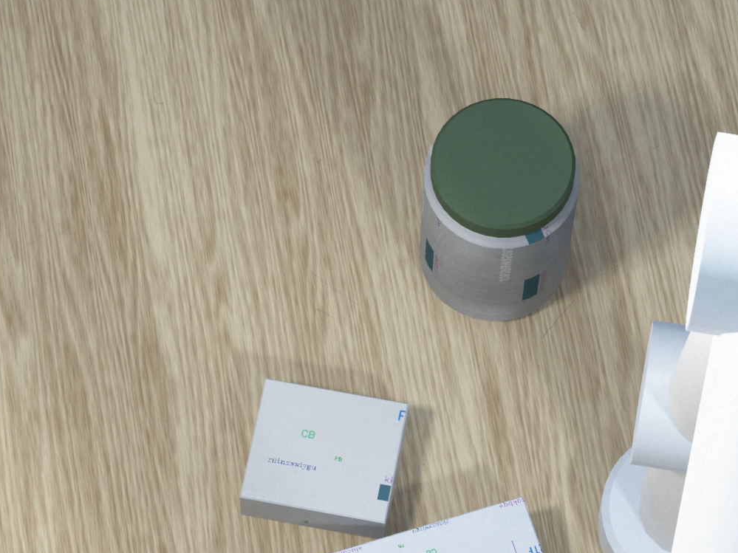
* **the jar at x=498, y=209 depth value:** 1.86 meters
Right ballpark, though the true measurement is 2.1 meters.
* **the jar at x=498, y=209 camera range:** 2.1 meters
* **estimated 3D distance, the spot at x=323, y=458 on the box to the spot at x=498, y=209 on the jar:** 0.2 meters
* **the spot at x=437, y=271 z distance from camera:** 2.19 meters
